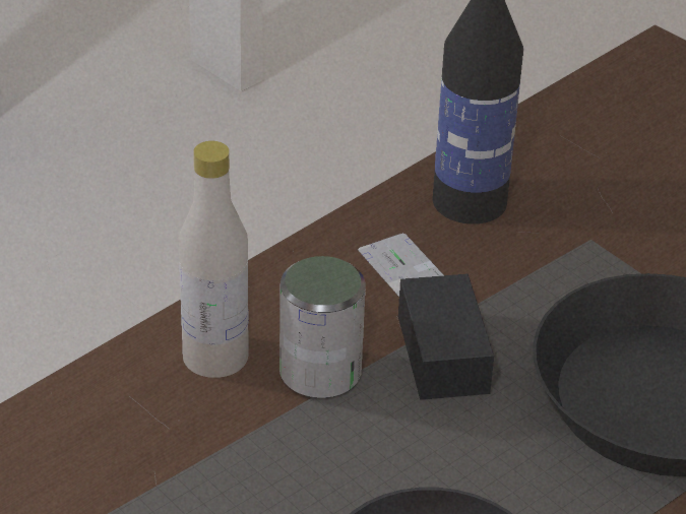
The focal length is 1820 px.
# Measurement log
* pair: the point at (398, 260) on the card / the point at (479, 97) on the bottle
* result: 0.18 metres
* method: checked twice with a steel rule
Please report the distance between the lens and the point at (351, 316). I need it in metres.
about 1.57 metres
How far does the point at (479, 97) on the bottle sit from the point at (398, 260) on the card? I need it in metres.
0.18 metres
